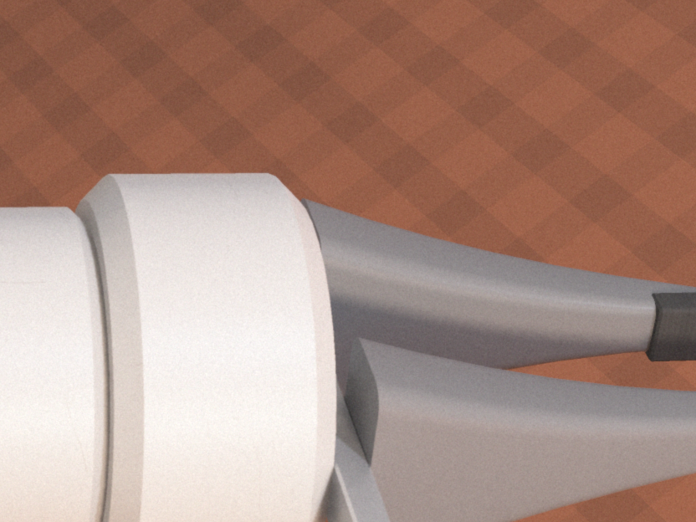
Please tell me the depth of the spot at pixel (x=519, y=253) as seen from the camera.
64.5 centimeters
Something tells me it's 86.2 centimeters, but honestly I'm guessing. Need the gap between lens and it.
64.5 centimeters
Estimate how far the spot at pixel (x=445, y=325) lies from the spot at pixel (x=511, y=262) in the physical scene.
1.9 centimeters
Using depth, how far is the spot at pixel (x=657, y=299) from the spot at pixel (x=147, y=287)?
11.1 centimeters
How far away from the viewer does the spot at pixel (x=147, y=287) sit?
39.4 centimeters
